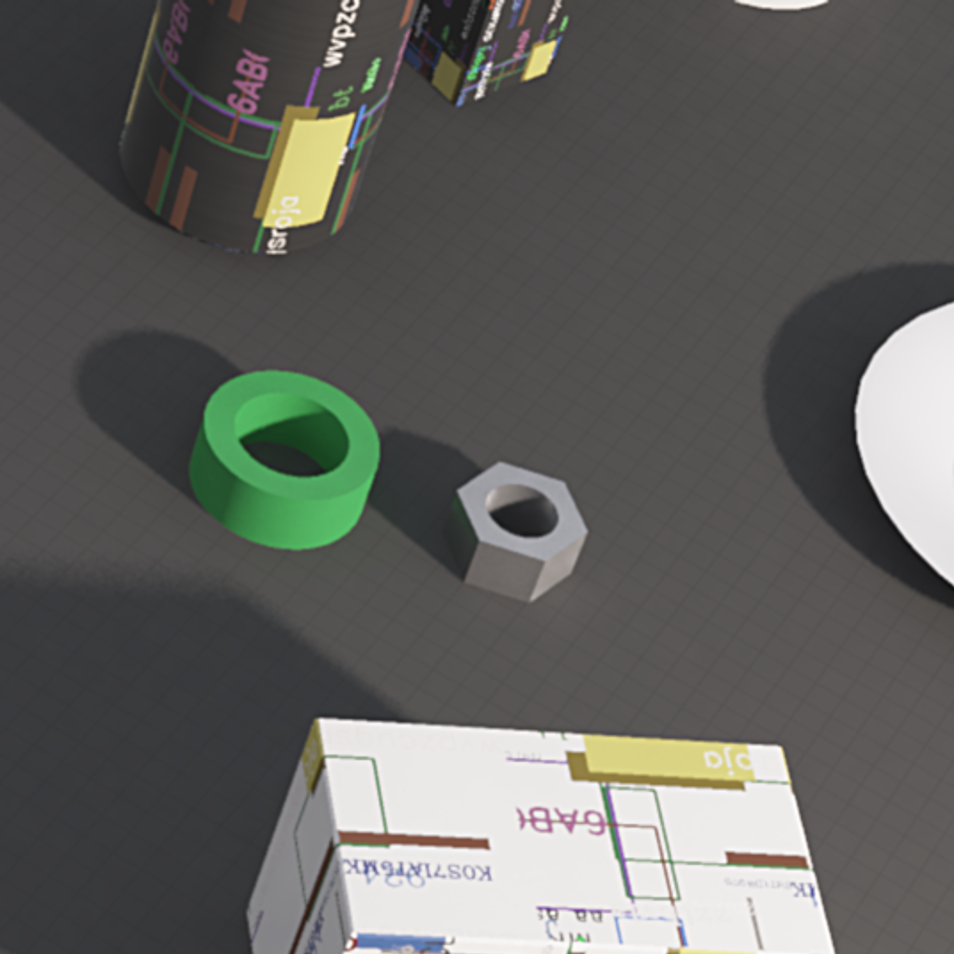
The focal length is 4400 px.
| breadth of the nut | 4 centimetres |
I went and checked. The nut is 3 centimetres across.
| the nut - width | 3 centimetres |
